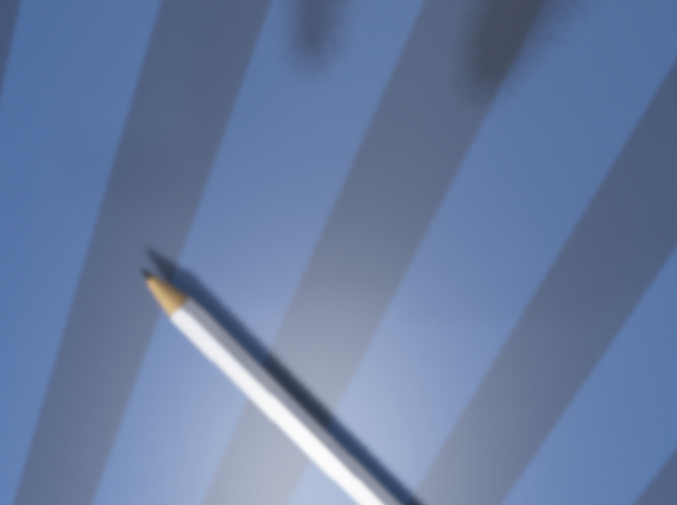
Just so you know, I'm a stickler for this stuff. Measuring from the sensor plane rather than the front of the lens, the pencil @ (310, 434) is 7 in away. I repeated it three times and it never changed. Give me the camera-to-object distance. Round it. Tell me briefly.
From what you told me, 7 in.
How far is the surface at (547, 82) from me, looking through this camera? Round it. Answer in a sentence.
The depth is 6 in.
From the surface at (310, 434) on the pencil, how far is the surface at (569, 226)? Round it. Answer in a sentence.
It comes to 3 in.
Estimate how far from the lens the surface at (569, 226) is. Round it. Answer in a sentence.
The depth is 6 in.
